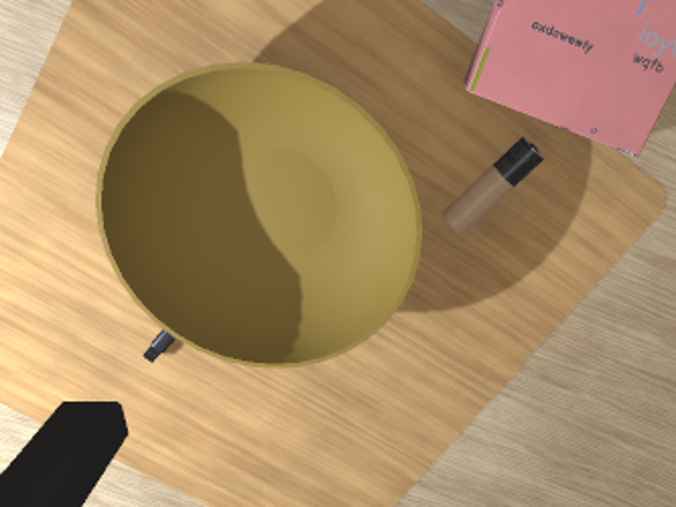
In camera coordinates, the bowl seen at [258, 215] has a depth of 0.408 m.
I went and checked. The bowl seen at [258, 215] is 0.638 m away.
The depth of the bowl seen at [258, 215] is 0.638 m.
